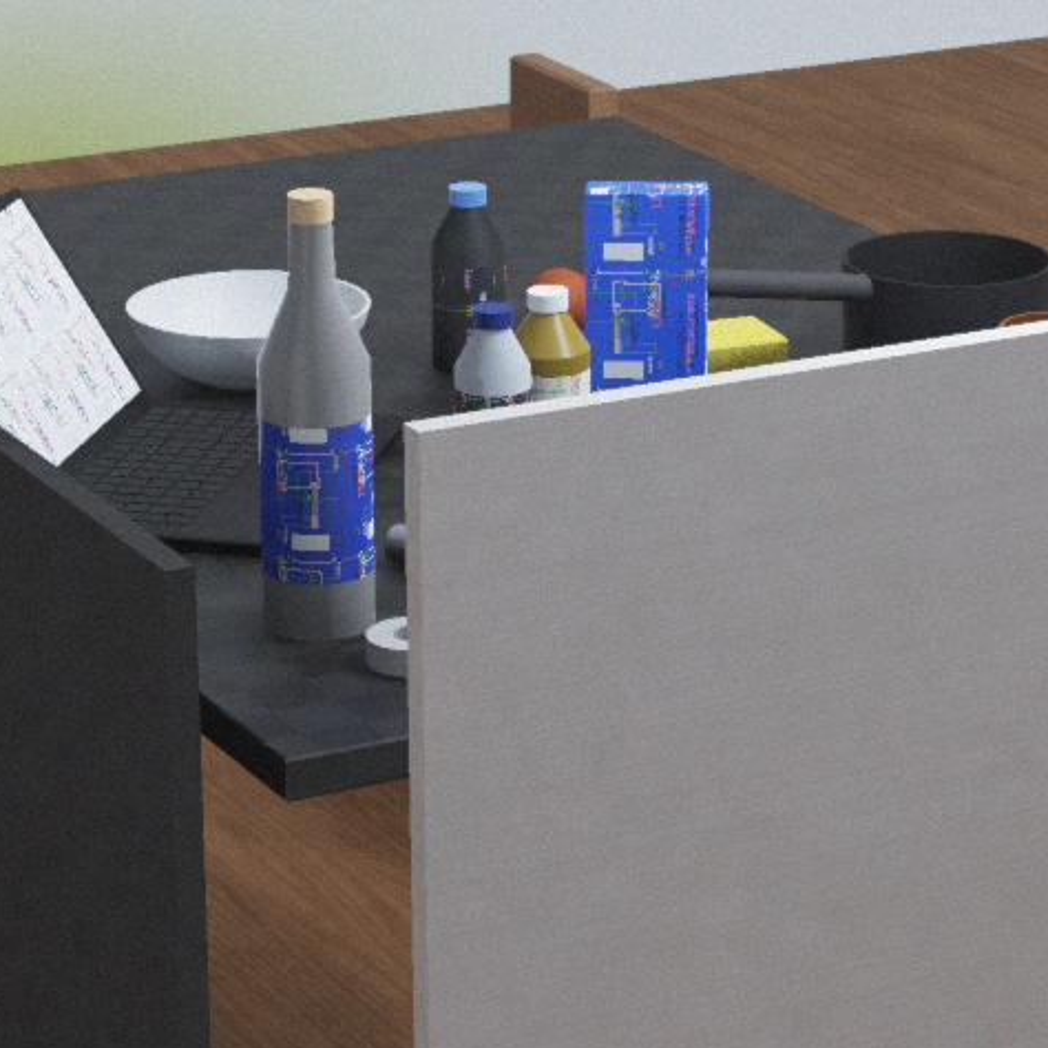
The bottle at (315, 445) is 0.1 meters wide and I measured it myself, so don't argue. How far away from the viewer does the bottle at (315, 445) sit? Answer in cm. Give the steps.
Real span = 10.0 cm, as given
Edge pixels: (260, 415), (370, 413)
Span in pixels = √((370 - 260)² + (415 - 413)²) = 110 px
Focal length ≈ 4650 px
Depth = focal length × real span / span in pixels = 4650 × 10.0 / 110 = 422.7 cm
